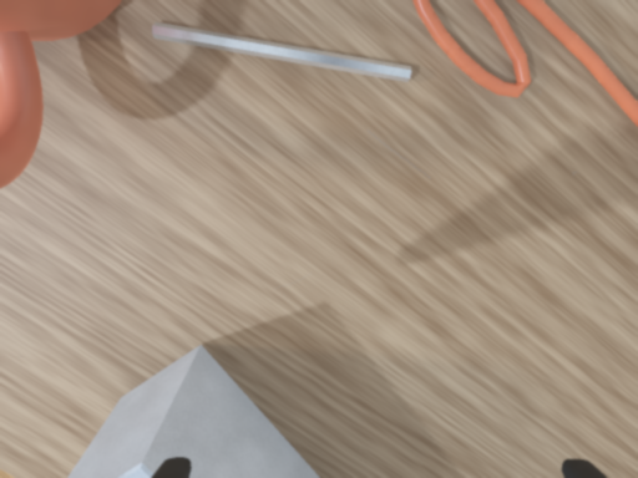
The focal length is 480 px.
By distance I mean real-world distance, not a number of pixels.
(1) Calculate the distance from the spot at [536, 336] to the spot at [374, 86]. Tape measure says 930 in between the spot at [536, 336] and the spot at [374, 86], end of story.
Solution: Roughly 4 in. The 930 in figure must have the wrong number or unit.
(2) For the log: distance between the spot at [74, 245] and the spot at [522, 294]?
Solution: ~6 in
